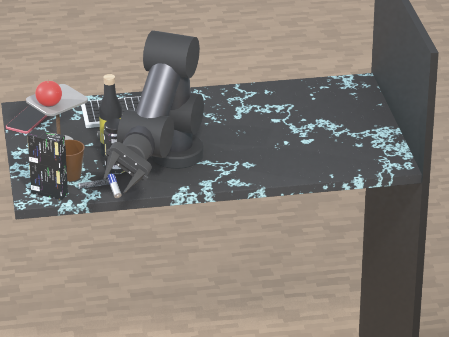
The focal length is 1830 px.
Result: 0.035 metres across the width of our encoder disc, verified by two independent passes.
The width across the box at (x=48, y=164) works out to 0.1 metres.
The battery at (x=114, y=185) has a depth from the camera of 4.4 metres.
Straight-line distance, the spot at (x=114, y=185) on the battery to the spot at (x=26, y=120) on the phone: 0.7 metres.
